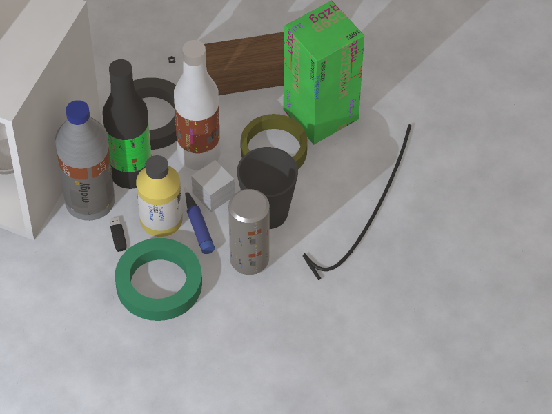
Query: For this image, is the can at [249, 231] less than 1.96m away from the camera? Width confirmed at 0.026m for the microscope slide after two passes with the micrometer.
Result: Nope.
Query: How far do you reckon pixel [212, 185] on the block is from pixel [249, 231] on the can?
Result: 0.15m.
